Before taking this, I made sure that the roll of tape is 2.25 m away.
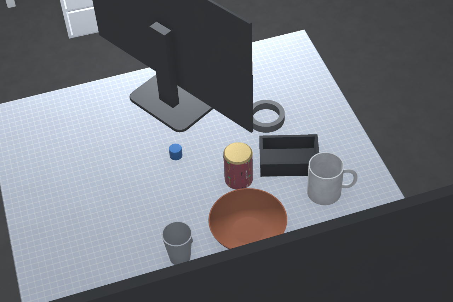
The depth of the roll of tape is 2.25 m.
